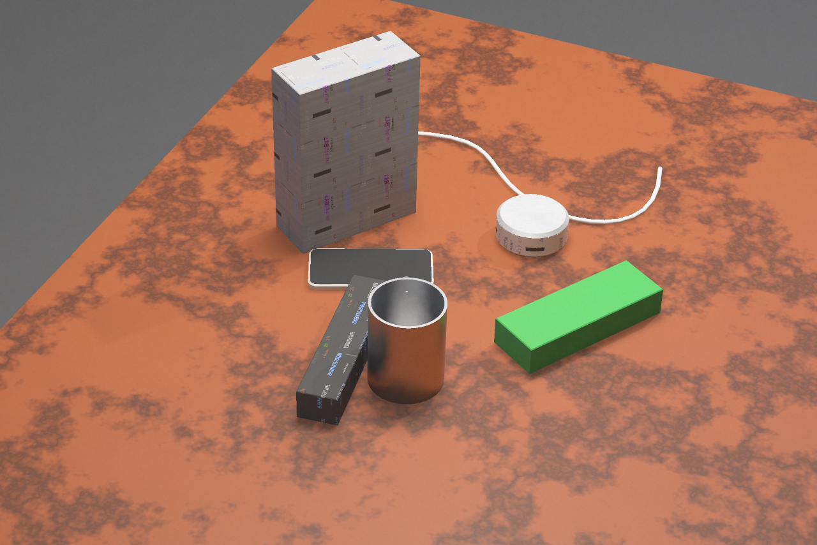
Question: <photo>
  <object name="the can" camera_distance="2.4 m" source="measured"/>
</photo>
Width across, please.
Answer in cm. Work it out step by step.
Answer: Depth ≈ 240.0 cm (your figure)
Edge pixels: (495, 222), (567, 228)
Span in the image = √((567 − 495)² + (228 − 222)²) = 72 px
Focal length ≈ 1790 px
True span = depth × span in the image / focal length = 240.0 × 72 / 1790 = 9.7 cm
